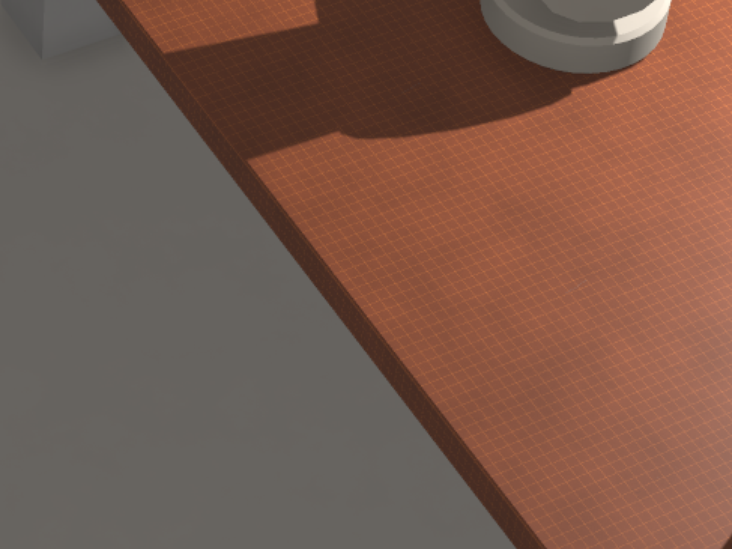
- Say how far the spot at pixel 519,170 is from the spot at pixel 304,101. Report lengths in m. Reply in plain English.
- The Euclidean distance from the spot at pixel 519,170 to the spot at pixel 304,101 measures 0.16 m.
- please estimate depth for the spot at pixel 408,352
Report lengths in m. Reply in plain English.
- Along the camera's viewing axis, the spot at pixel 408,352 is 2.2 m out.
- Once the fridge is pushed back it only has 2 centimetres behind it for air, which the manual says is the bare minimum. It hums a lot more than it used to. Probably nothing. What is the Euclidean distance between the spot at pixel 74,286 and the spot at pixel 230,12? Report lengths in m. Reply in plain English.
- The Euclidean distance from the spot at pixel 74,286 to the spot at pixel 230,12 measures 1.01 m.
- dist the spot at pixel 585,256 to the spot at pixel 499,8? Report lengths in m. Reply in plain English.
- Going straight from the spot at pixel 585,256 to the spot at pixel 499,8 covers 0.22 m.
